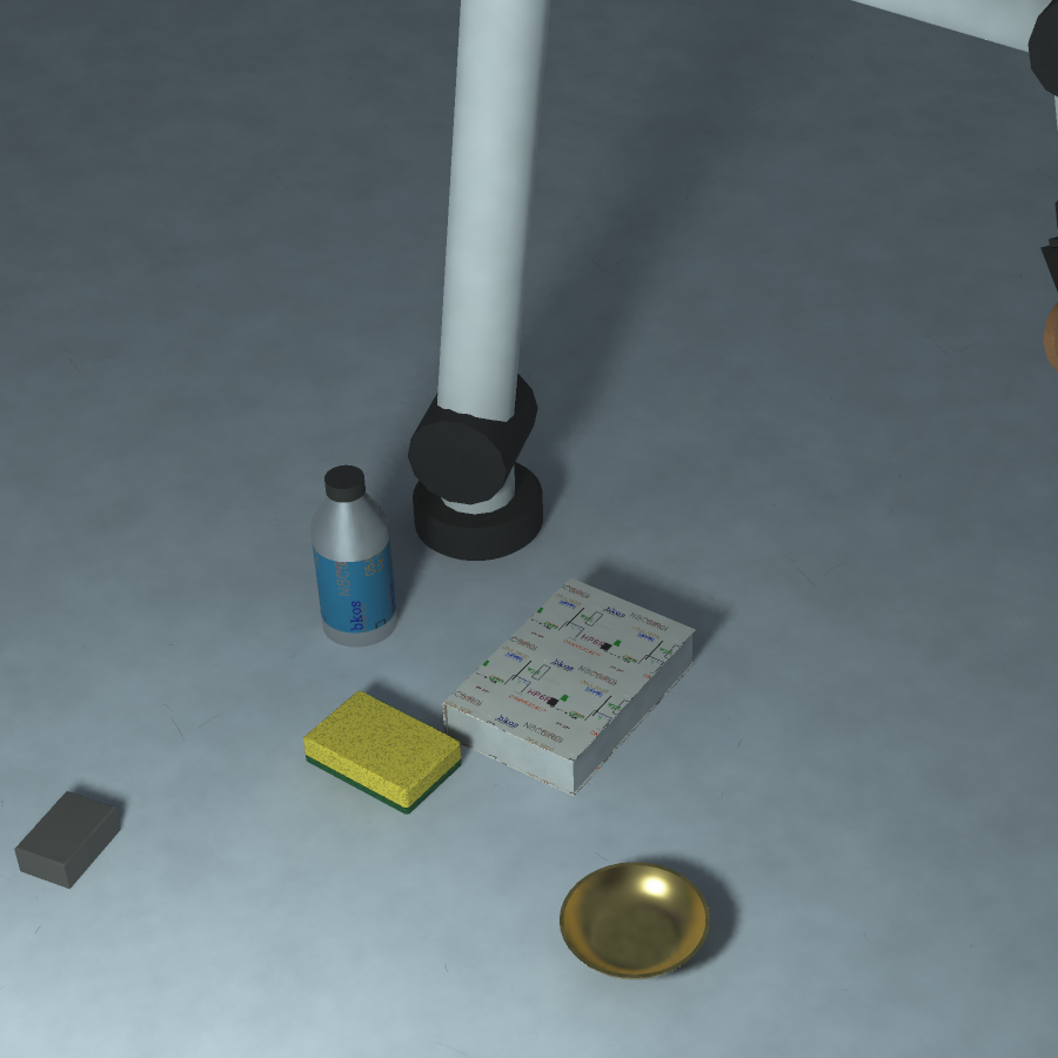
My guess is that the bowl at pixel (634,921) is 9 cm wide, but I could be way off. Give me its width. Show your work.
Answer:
Distance from the camera ≈ 142.4 cm
Endpoints: (560, 921), (709, 921)
Size in pixels = 709 - 560 = 149 px
Focal length ≈ 2100 px
Actual size = distance from the camera × size in pixels / focal length = 142.4 × 149 / 2100 = 10.1 cm
